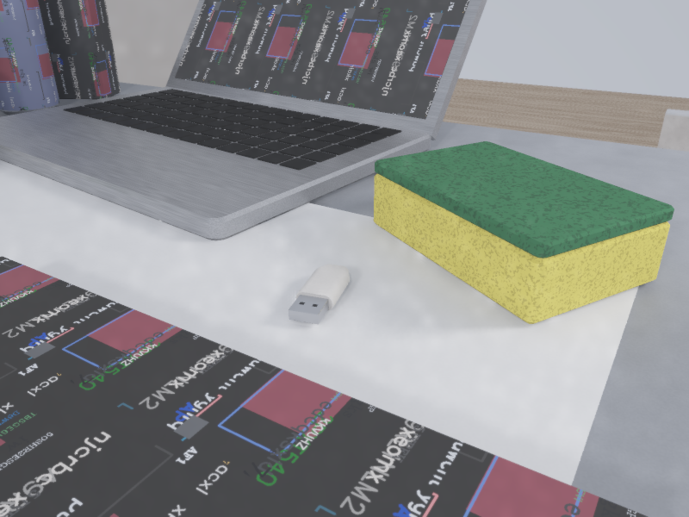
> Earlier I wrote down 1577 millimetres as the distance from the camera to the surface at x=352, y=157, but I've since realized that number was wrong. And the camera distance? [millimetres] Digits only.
374
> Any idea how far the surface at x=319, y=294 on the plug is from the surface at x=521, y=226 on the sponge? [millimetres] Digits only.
80
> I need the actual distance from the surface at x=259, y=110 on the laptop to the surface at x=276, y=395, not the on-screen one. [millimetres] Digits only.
363
